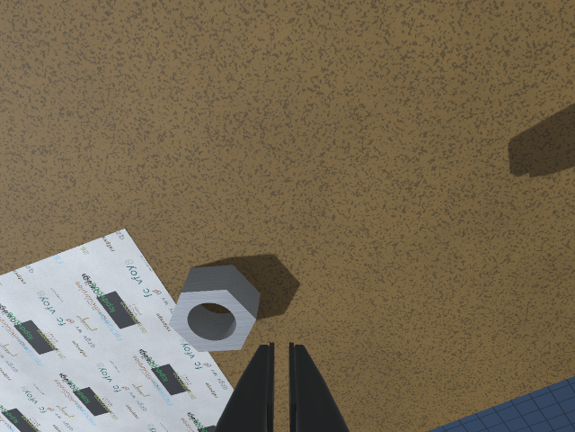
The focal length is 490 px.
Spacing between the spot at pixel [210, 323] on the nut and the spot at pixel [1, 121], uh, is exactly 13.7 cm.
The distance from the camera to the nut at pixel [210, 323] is 25.8 cm.
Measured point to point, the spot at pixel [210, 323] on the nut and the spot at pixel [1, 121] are 13.7 cm apart.
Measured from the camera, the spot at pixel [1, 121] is 21.9 cm away.
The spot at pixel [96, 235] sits 24.6 cm from the camera.
